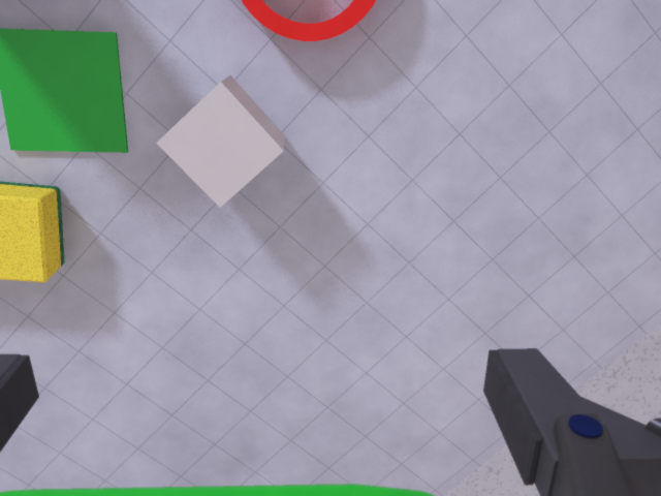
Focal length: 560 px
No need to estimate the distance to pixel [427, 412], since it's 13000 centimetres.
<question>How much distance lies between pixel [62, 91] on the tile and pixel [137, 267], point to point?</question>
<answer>13.4 centimetres</answer>
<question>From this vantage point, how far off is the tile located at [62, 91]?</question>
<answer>37.4 centimetres</answer>
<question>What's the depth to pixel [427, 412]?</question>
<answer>I think there's been a mix-up: it looks like 49.2 centimetres, not 13000 centimetres.</answer>
